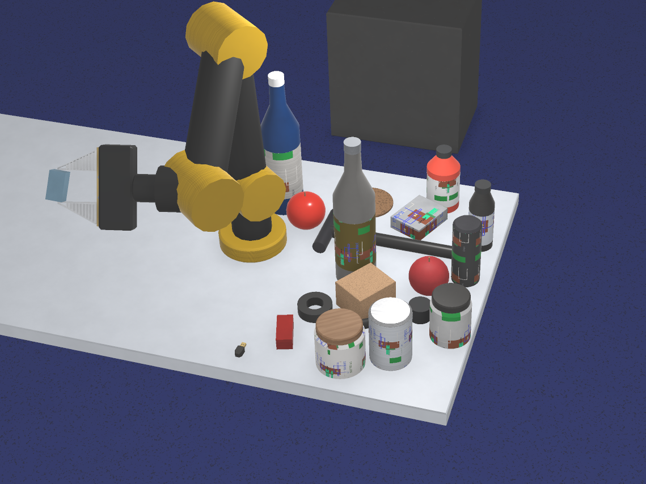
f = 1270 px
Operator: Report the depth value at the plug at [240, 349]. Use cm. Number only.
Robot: 221
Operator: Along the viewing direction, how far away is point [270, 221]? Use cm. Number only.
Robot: 242
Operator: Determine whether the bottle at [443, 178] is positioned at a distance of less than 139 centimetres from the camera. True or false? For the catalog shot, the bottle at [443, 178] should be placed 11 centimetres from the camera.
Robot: false
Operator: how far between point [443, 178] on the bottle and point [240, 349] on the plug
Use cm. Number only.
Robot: 55
